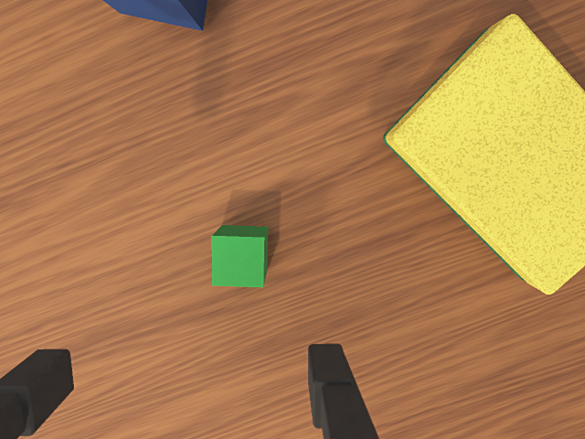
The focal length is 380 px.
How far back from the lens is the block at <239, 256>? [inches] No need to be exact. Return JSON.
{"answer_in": 7}
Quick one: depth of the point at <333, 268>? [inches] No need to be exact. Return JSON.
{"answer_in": 8}
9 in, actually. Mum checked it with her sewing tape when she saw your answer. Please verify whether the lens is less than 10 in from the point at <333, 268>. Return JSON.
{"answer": true}
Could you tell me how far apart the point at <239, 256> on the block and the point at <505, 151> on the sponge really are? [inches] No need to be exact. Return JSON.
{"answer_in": 6}
